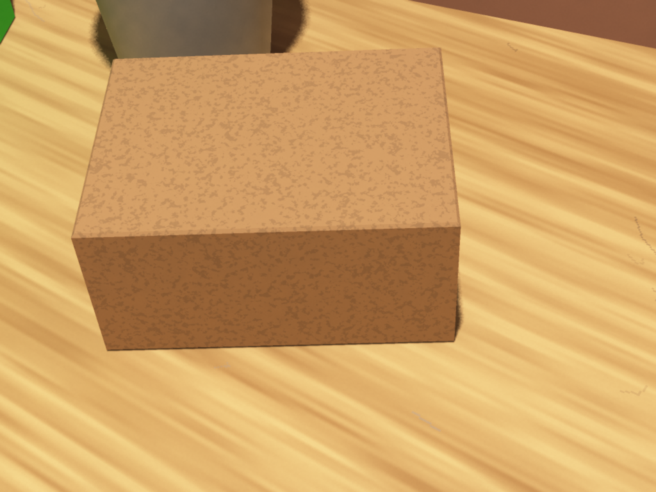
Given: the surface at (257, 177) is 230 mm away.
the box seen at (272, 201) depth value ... 225 mm.
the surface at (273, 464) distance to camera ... 225 mm.
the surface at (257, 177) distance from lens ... 230 mm.
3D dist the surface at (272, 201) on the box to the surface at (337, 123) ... 28 mm.
